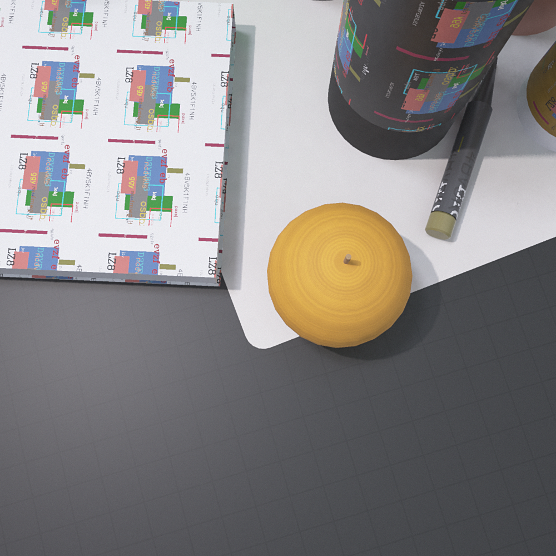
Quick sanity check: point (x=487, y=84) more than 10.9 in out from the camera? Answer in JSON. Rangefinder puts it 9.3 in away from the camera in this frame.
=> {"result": false}
